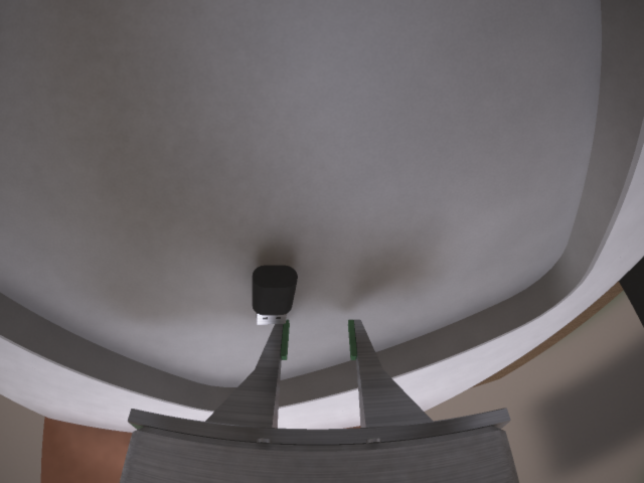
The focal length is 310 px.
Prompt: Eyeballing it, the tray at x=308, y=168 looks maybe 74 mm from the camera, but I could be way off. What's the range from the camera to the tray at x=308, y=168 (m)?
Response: 0.079 meters.

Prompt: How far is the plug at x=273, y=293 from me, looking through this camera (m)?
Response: 0.103 meters.

